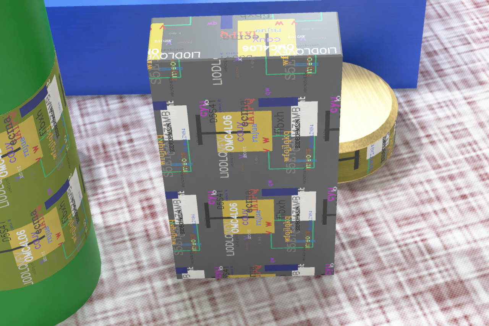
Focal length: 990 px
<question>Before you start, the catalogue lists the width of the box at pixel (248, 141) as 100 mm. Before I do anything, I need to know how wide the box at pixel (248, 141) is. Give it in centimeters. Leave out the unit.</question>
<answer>10</answer>
